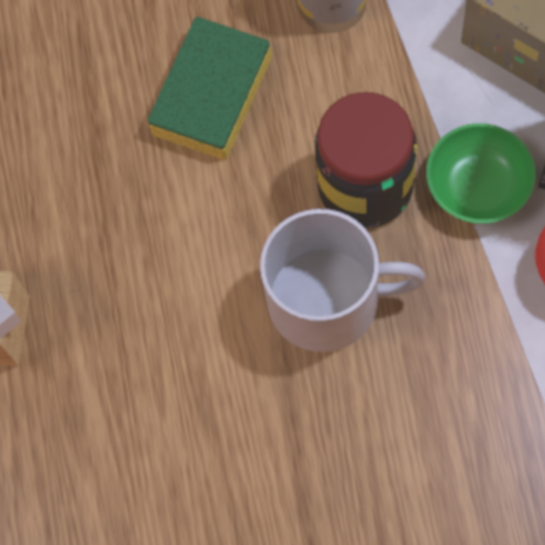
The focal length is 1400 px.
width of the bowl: 87mm.
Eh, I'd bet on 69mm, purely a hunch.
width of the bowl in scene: 87mm.
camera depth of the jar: 1066mm.
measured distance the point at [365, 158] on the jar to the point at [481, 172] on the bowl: 139mm.
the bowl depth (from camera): 1167mm.
